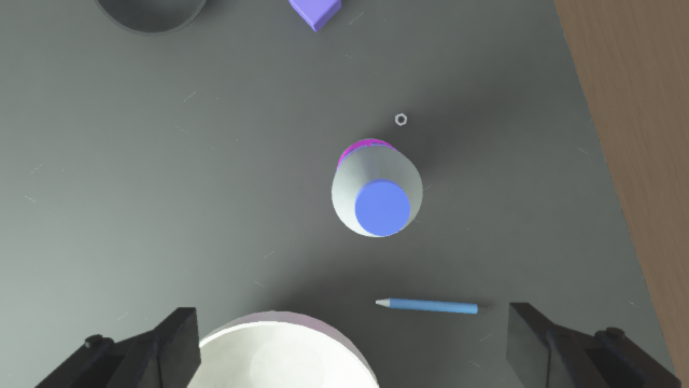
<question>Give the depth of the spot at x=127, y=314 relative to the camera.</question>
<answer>Approximately 410 millimeters</answer>
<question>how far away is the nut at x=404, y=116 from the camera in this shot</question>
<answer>Approximately 364 millimeters</answer>
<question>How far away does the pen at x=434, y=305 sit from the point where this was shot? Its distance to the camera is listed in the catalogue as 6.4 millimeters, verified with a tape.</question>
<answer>It looks closer to 393 millimeters, so I'd double-check that 6.4 millimeters.</answer>
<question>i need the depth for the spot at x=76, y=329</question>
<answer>Approximately 414 millimeters</answer>
